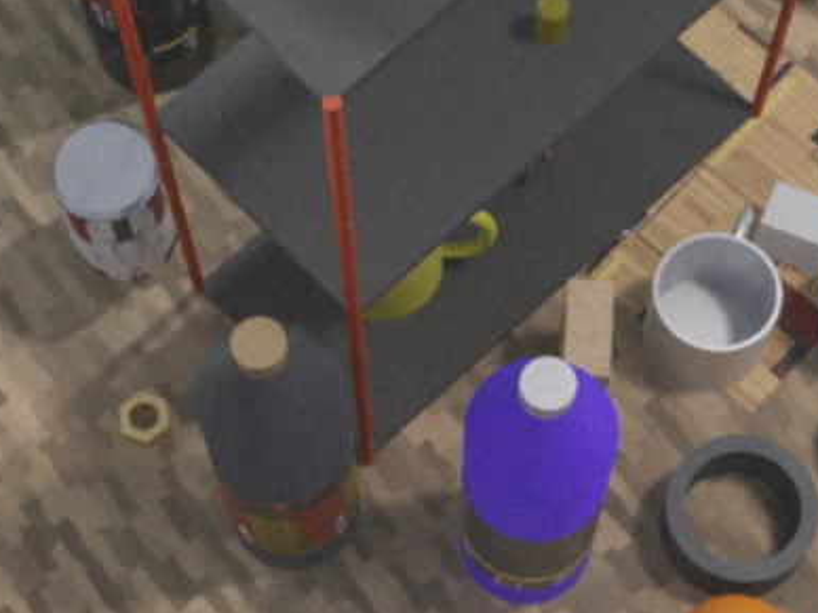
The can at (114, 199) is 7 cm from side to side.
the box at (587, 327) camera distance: 141 cm
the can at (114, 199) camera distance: 143 cm
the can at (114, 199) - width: 7 cm
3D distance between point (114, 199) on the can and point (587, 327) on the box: 33 cm
